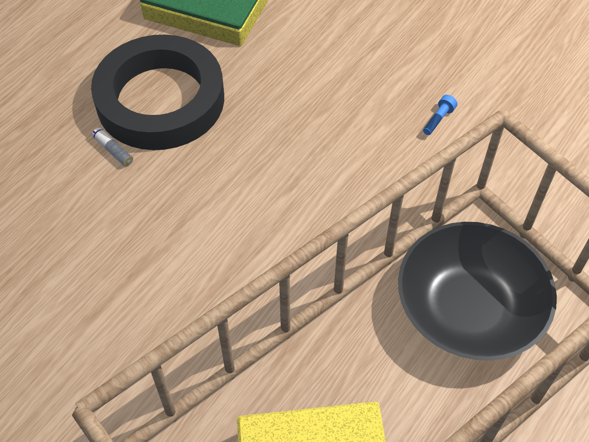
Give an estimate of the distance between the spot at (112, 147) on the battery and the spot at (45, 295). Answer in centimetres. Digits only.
14
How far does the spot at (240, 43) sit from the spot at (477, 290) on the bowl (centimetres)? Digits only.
32.1
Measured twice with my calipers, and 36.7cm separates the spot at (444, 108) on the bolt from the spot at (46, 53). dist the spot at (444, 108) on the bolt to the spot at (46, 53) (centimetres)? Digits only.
36.7
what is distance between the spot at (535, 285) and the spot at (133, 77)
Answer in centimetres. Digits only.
39.4
